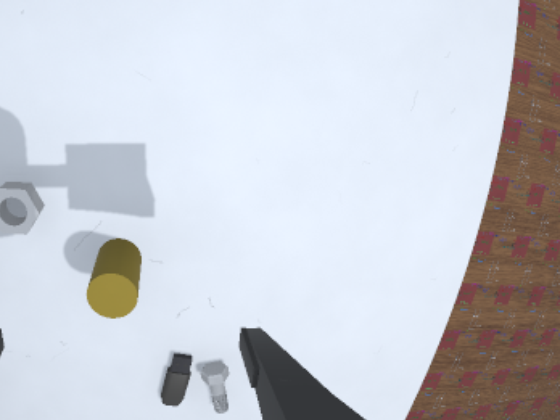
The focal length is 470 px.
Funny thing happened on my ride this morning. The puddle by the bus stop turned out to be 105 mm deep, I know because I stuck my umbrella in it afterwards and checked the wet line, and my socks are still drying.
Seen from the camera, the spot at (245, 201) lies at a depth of 262 mm.
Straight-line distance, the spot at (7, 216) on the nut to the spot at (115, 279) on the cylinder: 76 mm.
